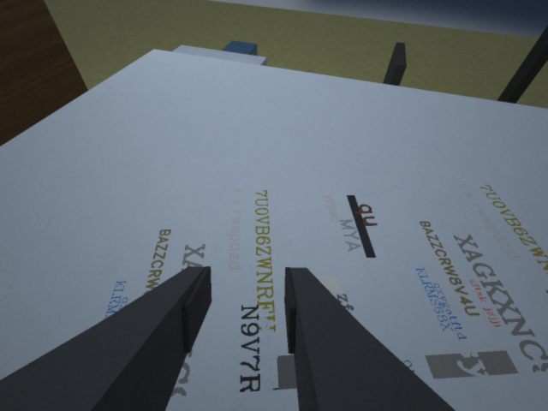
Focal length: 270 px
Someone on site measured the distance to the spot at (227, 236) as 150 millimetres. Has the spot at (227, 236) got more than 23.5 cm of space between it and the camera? Nope
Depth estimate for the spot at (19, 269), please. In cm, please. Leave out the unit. 13.4
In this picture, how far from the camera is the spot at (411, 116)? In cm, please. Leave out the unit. 23.8
